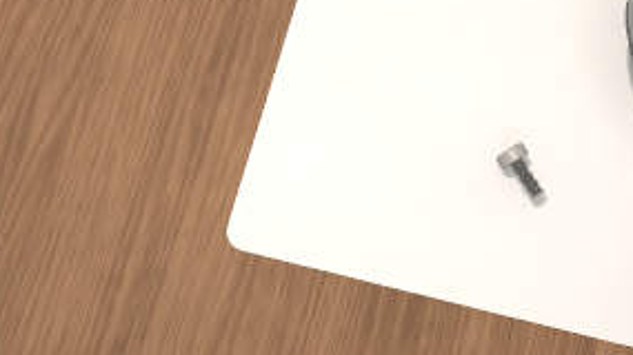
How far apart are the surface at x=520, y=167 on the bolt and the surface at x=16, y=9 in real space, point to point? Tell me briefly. approx 32.7 centimeters
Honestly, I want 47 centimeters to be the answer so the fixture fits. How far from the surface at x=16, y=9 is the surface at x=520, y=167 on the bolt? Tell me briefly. ~32.7 centimeters
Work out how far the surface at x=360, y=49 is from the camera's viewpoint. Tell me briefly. 40.1 centimeters, roughly.
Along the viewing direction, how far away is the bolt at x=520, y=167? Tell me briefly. Close to 36.5 centimeters.
